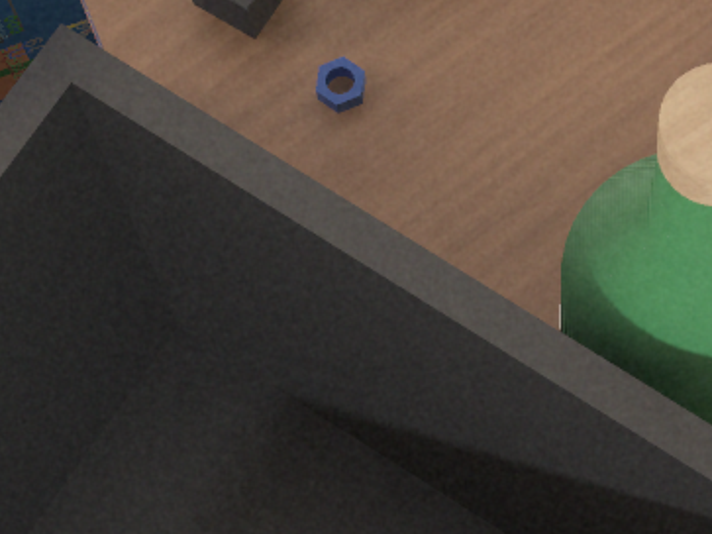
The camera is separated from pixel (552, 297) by 0.945 metres.
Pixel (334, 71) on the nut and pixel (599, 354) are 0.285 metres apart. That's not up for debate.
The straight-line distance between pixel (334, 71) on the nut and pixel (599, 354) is 0.285 metres.
